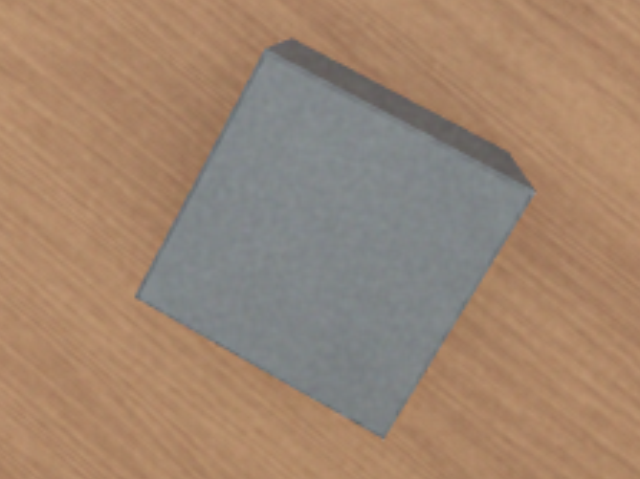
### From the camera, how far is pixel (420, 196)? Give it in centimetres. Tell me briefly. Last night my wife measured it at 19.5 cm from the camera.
Using the given value, 19.5 cm.

